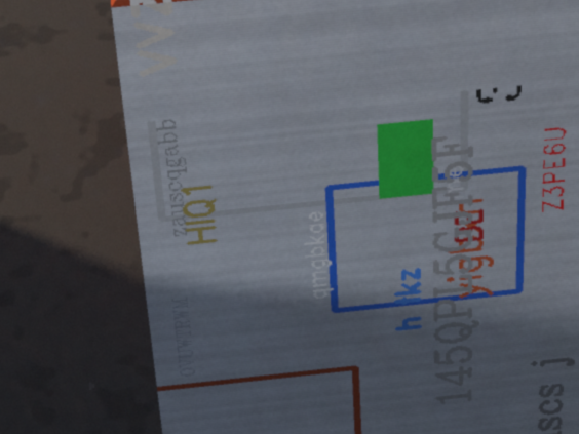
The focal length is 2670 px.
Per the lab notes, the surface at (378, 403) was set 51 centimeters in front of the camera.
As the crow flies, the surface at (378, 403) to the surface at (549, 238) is 5 centimeters.
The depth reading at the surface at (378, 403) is 51 centimeters.
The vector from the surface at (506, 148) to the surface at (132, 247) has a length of 21 centimeters.
